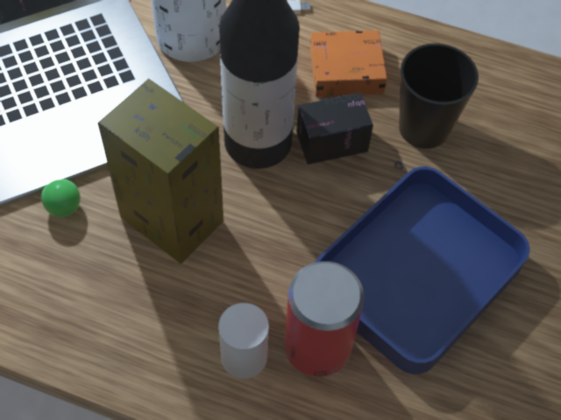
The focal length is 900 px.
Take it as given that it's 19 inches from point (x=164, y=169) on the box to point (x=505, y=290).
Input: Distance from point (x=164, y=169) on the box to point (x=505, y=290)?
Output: 19 inches
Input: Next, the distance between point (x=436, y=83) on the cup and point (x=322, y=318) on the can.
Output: I get 18 inches.
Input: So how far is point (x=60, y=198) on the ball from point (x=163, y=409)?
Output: 12.2 inches
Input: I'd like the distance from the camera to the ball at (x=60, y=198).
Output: 46.1 inches from the camera.
